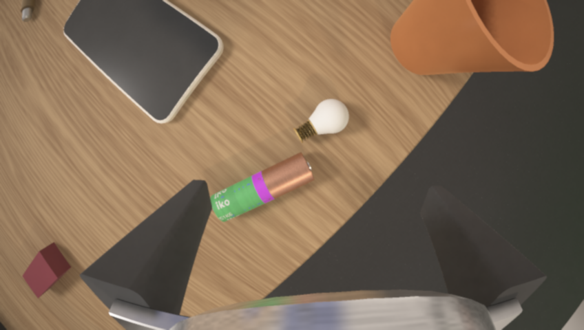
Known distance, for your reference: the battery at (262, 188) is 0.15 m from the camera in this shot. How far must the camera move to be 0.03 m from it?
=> 0.12 m
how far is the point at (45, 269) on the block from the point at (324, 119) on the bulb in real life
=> 0.28 m
